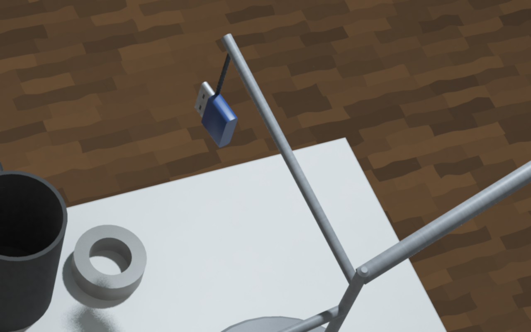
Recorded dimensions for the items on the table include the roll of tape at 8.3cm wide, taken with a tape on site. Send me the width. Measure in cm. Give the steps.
True span ~ 8.3 cm (given)
There's nothing to calculate: the width is 8.3 cm.
